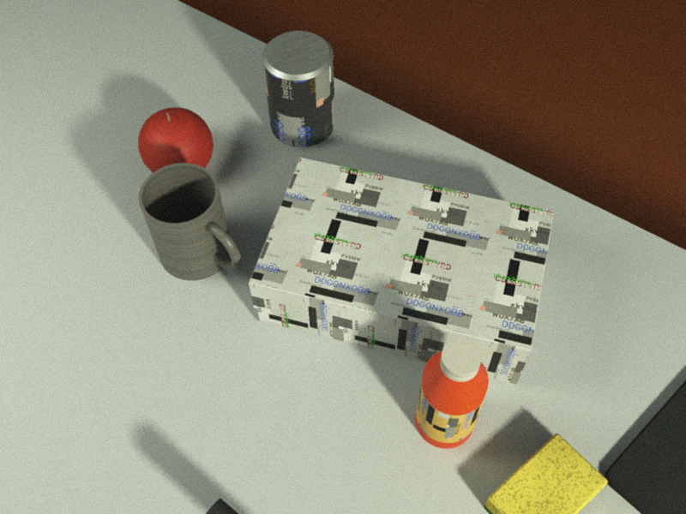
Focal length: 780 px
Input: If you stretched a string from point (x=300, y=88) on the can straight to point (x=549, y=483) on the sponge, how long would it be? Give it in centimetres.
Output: Approx. 44.7 cm.
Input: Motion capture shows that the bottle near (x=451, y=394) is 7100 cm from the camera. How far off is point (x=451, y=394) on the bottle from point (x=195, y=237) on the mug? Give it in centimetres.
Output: Approx. 28.2 cm.
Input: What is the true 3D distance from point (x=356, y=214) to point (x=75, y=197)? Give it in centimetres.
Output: Approx. 32 cm.
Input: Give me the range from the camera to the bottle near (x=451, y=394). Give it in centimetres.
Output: 7100 cm can't be right. It looks like about 60.5 cm.
